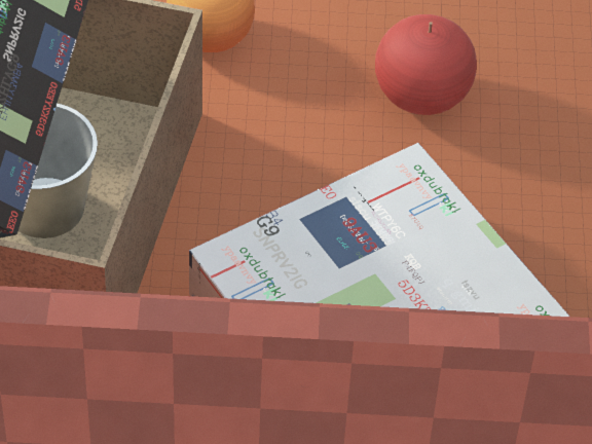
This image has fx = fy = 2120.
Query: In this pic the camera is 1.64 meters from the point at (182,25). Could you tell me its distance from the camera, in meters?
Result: 1.64
